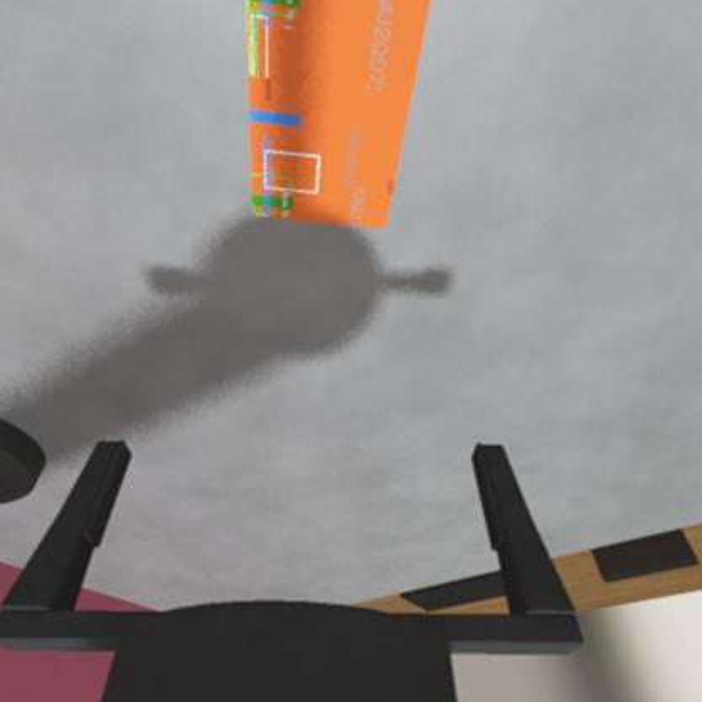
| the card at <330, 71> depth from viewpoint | 15cm. |
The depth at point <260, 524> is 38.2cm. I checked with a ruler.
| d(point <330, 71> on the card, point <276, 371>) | 14.7cm. |
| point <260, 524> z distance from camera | 38.2cm. |
